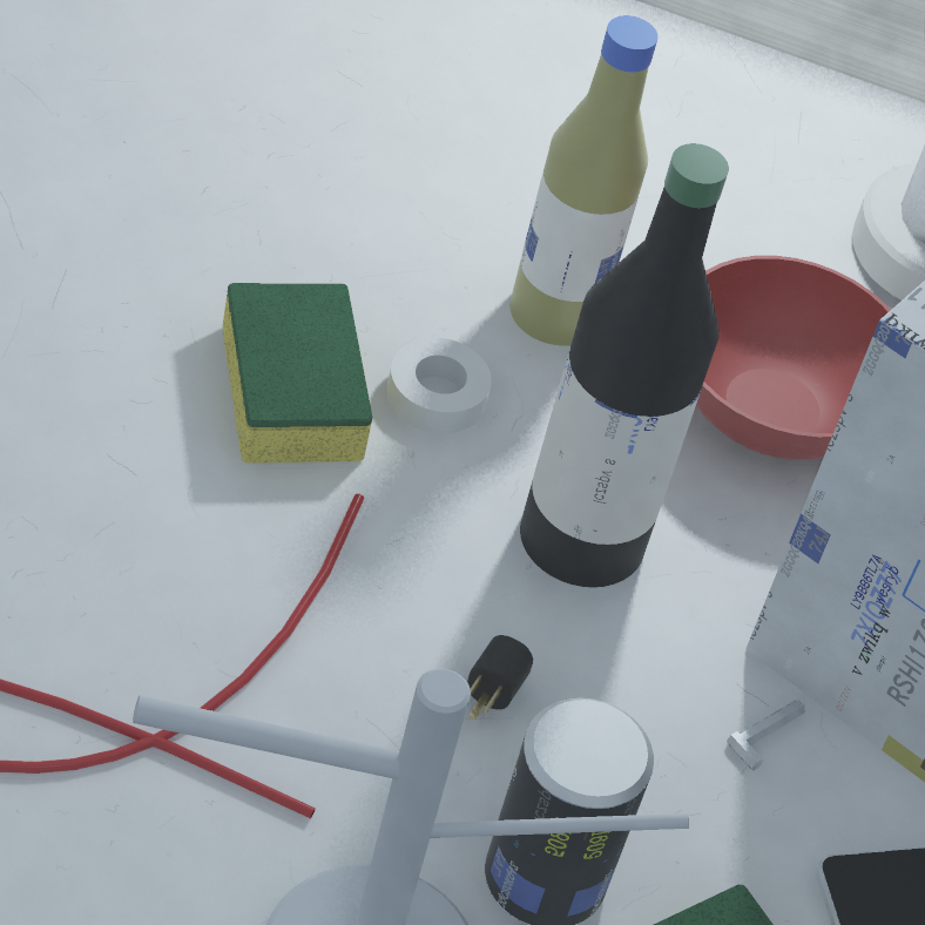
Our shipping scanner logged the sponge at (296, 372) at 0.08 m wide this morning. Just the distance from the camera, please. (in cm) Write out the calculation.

Real size = 8.0 cm (from the question)
Edge pixels: (230, 381), (362, 362)
Size in the image = sqrt((362 - 230)^2 + (381 - 362)^2) = 133 px
Focal length ≈ 2610 px
Distance = focal length * real size / size in the image = 2610 * 8.0 / 133 = 157.0 cm
